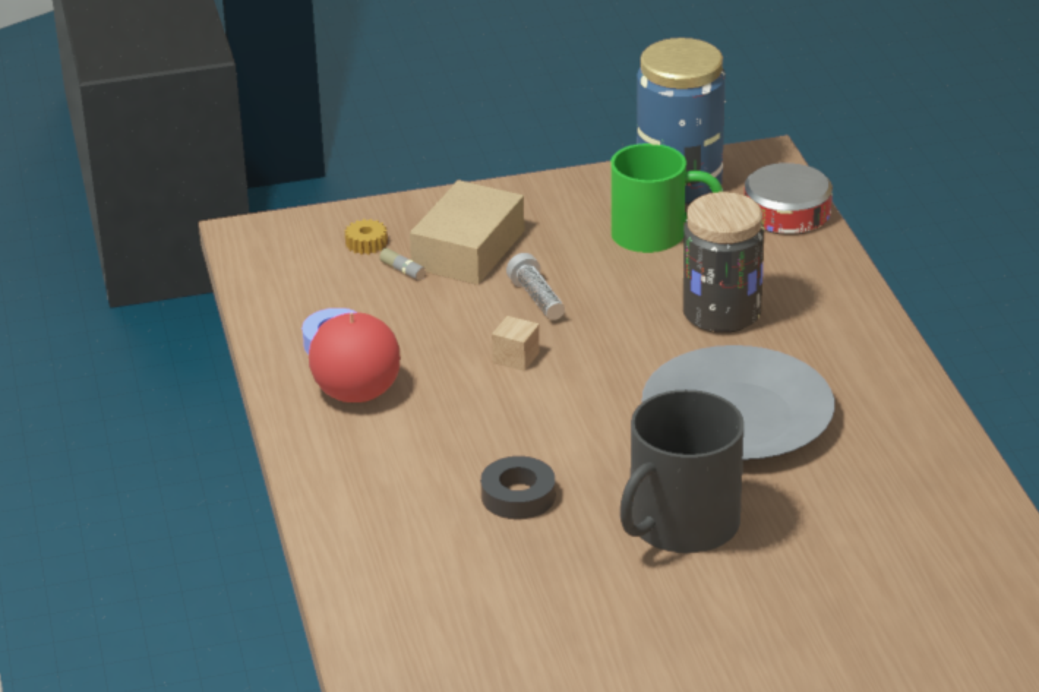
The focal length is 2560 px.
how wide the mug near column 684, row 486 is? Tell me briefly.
Close to 0.09 m.
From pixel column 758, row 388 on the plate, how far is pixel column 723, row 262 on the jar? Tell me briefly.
My estimate is 0.12 m.
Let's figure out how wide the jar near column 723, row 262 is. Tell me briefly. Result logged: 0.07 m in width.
The answer is 0.07 m.
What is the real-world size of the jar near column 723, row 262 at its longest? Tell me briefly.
It's 0.12 m long.
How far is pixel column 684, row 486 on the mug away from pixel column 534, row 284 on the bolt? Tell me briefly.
Straight line: 0.37 m.
